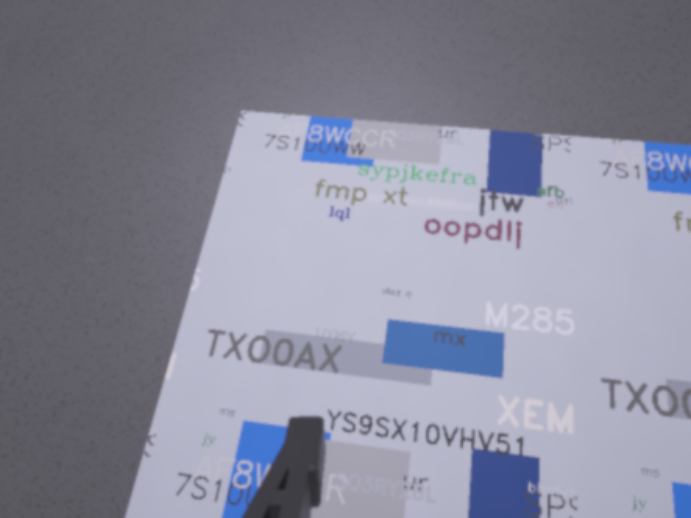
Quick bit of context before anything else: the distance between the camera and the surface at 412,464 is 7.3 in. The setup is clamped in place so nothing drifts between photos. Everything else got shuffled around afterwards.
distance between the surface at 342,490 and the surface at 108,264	5 in
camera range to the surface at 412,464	7.3 in
